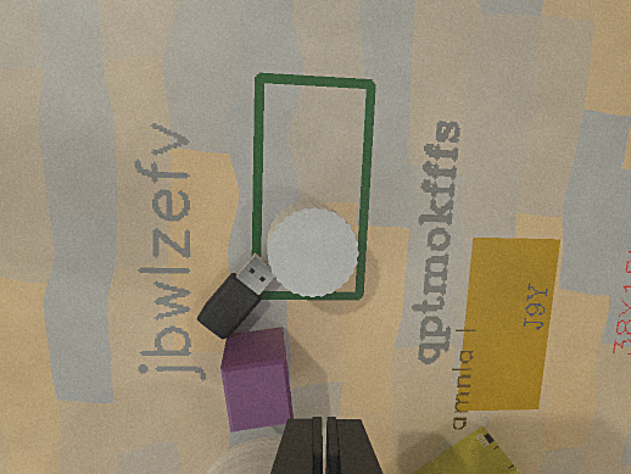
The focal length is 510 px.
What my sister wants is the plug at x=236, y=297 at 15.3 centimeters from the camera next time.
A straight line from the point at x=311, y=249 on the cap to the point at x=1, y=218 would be 11.9 centimeters long.
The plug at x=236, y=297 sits 20 centimeters from the camera.
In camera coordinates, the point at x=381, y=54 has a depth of 19.8 centimeters.
